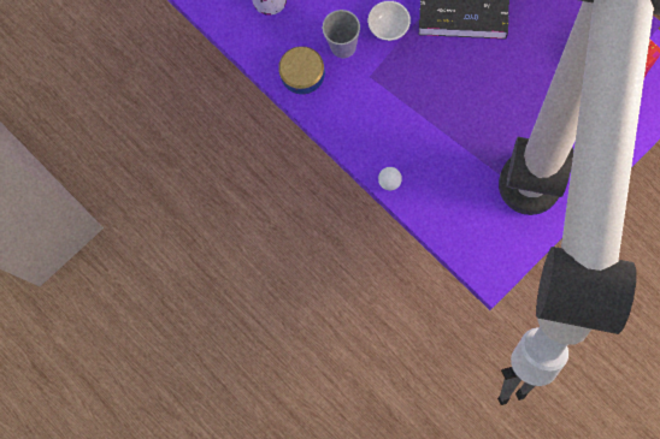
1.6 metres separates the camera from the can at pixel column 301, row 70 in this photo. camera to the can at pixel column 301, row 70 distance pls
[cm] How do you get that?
Distance from the camera = 160.0 cm (given)
So the depth is 160.0 cm.
